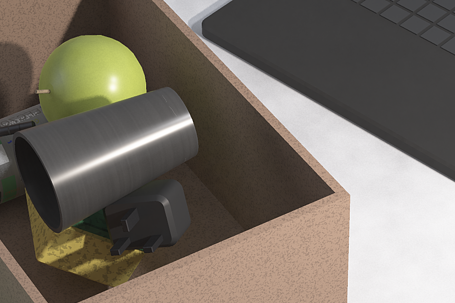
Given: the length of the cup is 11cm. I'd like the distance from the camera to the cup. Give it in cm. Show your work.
Actual size = 11.0 cm (given)
Opposite edges: (25, 188), (186, 108)
Size in pixels = sqrt((186 - 25)^2 + (188 - 108)^2) = 180 px
Focal length: about 2090 px
Distance from the camera = focal length * actual size / size in pixels = 2090 * 11.0 / 180 = 127.7 cm
